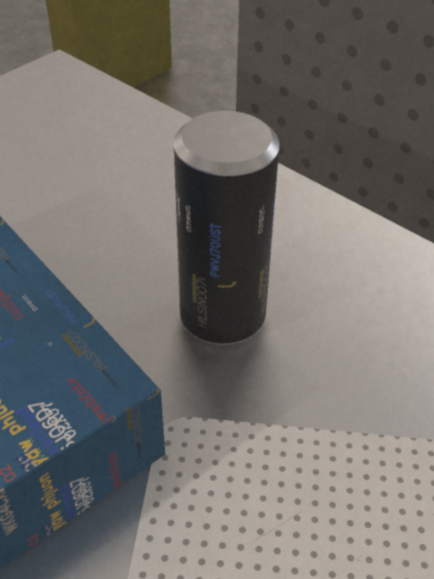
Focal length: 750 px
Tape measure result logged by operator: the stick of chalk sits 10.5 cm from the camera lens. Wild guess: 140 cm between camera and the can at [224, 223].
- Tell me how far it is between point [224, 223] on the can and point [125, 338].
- about 11.5 cm
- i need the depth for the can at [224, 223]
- about 37.5 cm
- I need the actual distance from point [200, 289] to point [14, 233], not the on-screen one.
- about 11.1 cm
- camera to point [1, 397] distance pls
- about 35.2 cm
